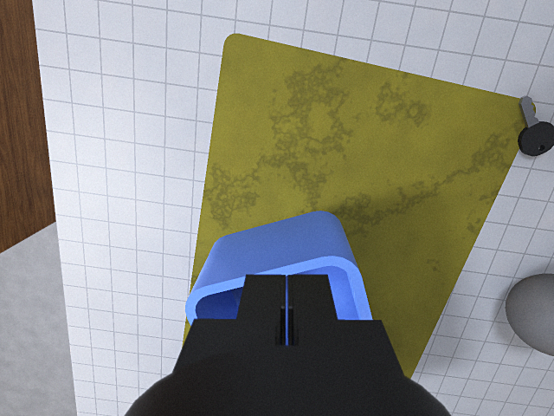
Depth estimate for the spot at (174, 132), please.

8.9 in.

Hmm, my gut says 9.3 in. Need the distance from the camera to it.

8.9 in.

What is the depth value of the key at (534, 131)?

8.4 in.

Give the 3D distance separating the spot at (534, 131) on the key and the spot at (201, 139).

8.7 in.

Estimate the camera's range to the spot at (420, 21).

7.8 in.

